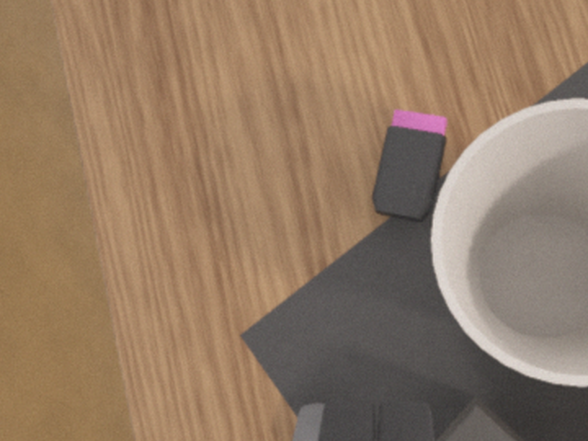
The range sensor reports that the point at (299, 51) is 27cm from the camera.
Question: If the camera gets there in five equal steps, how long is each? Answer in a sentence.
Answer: It works out to 5.4cm.

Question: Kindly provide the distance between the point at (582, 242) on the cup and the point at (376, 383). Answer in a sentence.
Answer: I get 9.4cm.

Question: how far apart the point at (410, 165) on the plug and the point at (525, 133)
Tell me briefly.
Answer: Straight line: 7.2cm.

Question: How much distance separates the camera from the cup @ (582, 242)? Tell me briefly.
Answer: Depth: 21.8cm.

